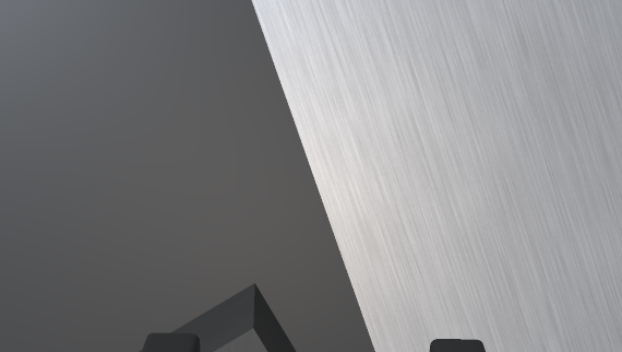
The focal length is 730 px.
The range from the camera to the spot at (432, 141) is 19.5 centimeters.
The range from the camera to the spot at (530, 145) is 19.7 centimeters.
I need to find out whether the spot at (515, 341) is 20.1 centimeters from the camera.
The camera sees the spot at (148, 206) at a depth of 19 centimeters.
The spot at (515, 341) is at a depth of 20 centimeters.
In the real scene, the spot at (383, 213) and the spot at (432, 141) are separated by 2.3 centimeters, point to point.
